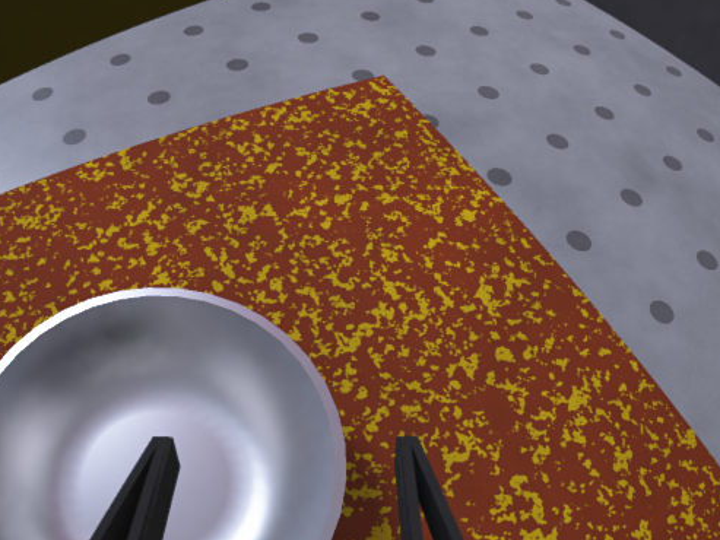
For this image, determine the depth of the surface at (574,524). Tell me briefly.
Roughly 17.8 cm.
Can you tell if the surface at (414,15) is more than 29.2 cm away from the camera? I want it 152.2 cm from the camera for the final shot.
yes
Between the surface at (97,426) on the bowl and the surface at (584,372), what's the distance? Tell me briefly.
Just about 16.4 cm.
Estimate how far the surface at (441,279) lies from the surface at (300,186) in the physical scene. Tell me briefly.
About 7 cm, straight-line.
